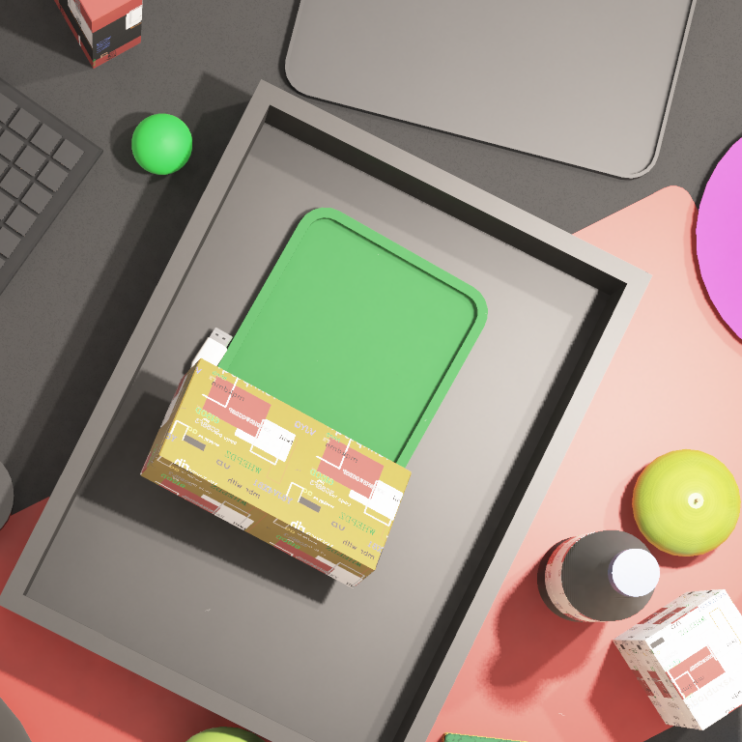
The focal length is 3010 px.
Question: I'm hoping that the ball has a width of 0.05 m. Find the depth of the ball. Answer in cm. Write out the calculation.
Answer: Real span ≈ 4.2 cm
Endpoints: (131, 144), (191, 144)
Span in the image = 191 − 131 = 60 px
Distance = focal length × real span / span in the image = 3010 × 4.2 / 60 = 210.7 cm
